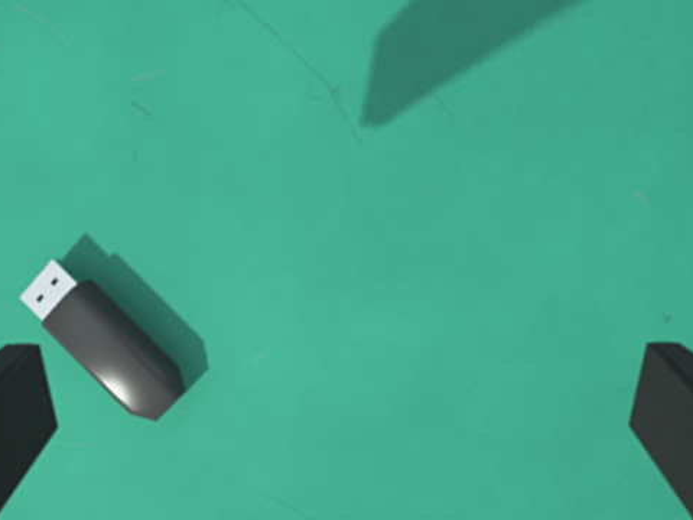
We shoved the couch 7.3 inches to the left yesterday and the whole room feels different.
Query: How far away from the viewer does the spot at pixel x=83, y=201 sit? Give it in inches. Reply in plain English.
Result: The spot at pixel x=83, y=201 sits about 6 inches away.
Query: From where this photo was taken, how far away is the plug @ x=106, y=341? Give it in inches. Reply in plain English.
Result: I'd say 5.8 inches.
